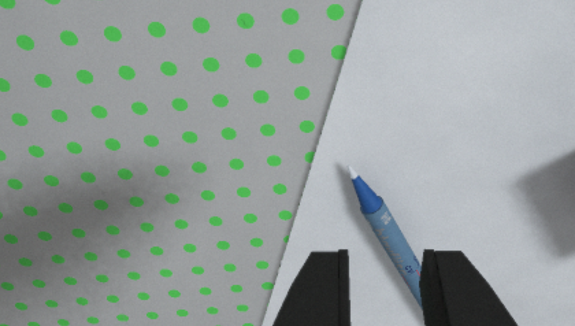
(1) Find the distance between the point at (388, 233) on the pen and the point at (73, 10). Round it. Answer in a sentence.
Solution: They're about 15 cm apart.
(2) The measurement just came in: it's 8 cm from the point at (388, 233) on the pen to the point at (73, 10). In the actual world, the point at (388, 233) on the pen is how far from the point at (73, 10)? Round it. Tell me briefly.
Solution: 8 cm
